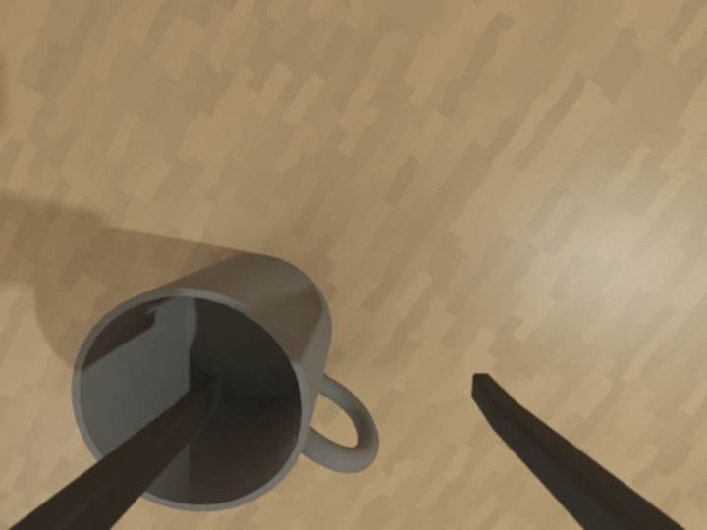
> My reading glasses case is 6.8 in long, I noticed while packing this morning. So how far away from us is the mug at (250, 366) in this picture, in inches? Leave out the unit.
8.5
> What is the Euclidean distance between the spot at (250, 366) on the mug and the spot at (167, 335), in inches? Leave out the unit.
1.9
